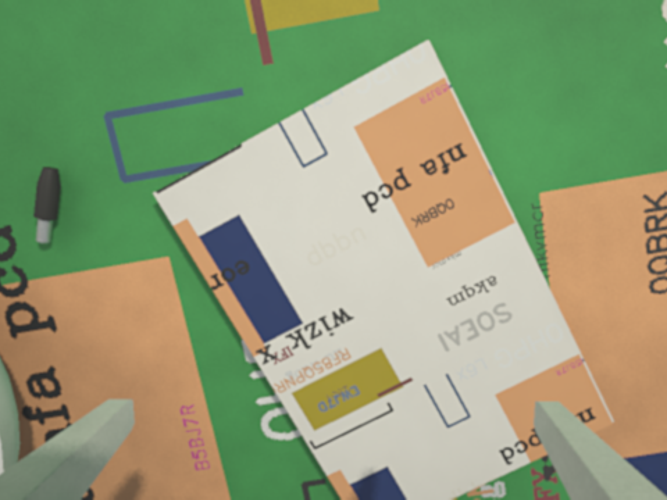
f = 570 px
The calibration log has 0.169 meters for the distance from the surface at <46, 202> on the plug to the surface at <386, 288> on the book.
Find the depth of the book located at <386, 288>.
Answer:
The z-distance from the camera to the book located at <386, 288> is 0.279 meters.
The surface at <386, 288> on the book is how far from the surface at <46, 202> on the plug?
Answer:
In the real scene, the surface at <46, 202> on the plug and the surface at <386, 288> on the book are separated by 0.169 meters, point to point.
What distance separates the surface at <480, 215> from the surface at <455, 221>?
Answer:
A string stretched from the surface at <480, 215> to the surface at <455, 221> would measure 0.012 meters.
